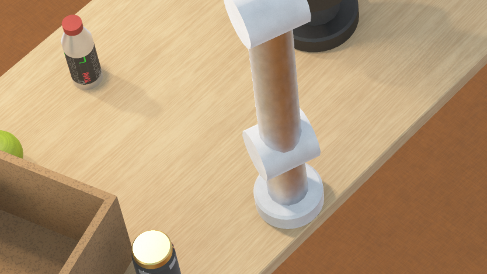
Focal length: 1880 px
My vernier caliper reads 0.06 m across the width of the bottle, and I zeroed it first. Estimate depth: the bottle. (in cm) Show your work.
Physical size ≈ 6.0 cm (your figure)
Edges: (65, 56), (94, 48)
Size in pixels = √((94 - 65)² + (56 - 48)²) = 30 px
Depth = focal length · physical size / size in pixels = 1880 · 6.0 / 30 = 376.0 cm
